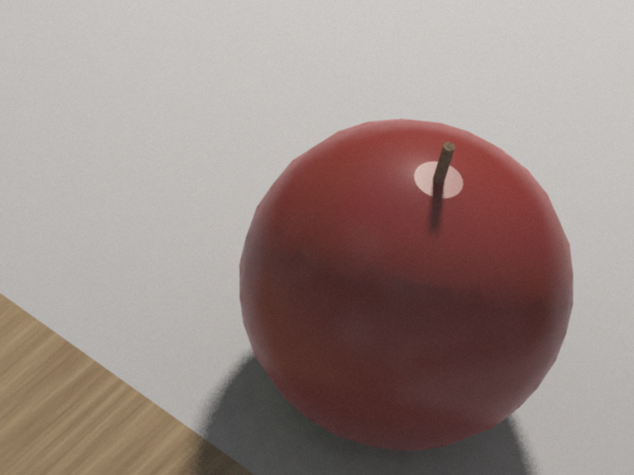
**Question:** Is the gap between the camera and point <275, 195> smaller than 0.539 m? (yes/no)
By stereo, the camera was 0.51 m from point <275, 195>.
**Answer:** yes

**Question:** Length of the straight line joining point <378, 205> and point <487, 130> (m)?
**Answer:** Straight line: 0.107 m.

